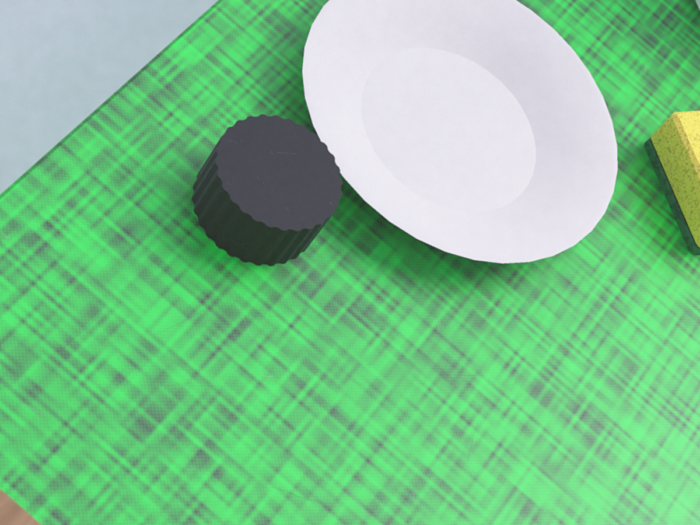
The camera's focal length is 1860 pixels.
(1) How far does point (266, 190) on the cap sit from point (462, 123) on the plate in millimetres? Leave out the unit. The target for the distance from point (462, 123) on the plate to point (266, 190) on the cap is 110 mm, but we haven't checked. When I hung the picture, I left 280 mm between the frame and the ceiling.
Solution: 138
